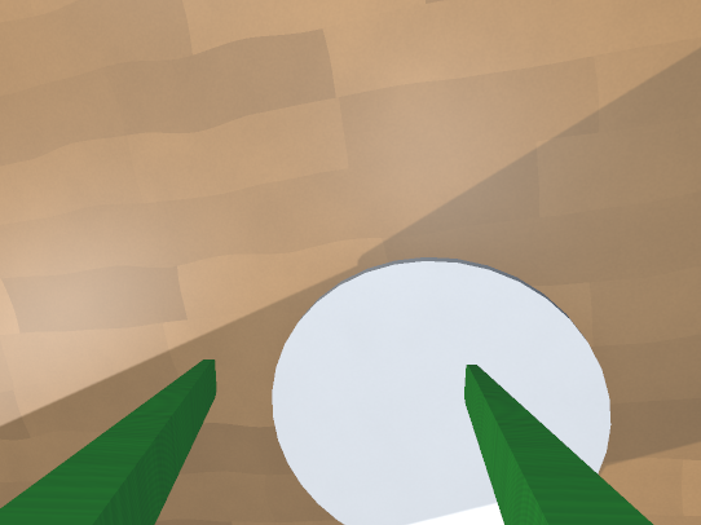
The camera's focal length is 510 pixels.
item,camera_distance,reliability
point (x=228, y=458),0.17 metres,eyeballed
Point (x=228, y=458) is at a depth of 0.175 metres.
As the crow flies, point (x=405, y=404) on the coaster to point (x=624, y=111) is 0.099 metres.
